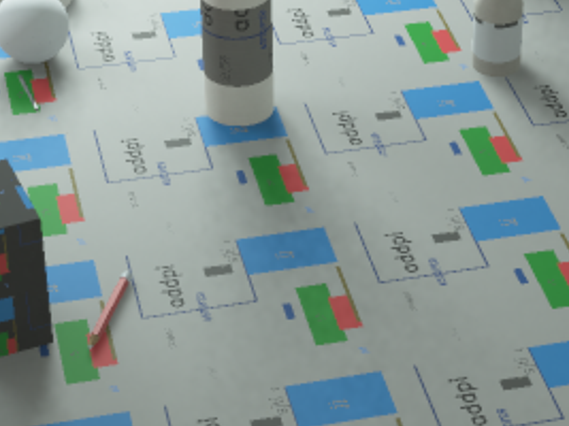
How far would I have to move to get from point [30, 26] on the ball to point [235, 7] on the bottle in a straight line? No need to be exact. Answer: 0.2 m
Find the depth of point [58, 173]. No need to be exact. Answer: 1.7 m
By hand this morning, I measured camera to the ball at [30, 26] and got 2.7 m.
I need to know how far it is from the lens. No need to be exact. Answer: 2.7 m
